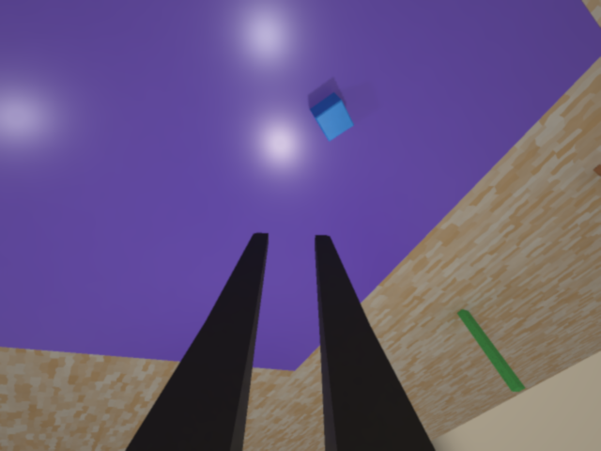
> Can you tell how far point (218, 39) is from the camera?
28.8 centimetres
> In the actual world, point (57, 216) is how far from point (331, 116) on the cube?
37.4 centimetres
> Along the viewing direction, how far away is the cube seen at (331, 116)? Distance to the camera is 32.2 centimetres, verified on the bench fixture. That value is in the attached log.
32.2 centimetres
